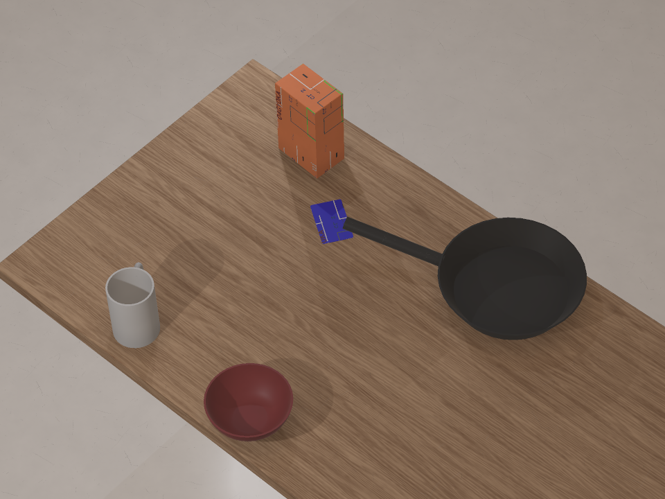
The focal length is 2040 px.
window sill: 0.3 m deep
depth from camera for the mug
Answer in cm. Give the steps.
Actual size ~ 13.2 cm
Edge pixels: (126, 267), (139, 347)
Size in pixels = sqrt((139 - 126)**2 + (347 - 267)**2) = 81 px
Distance from the camera = focal length * actual size / size in pixels = 2040 * 13.2 / 81 = 332.4 cm
